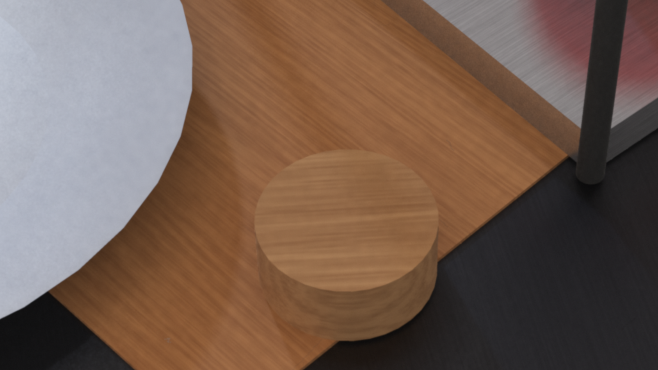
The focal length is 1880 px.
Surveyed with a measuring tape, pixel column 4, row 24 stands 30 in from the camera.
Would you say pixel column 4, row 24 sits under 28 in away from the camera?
no

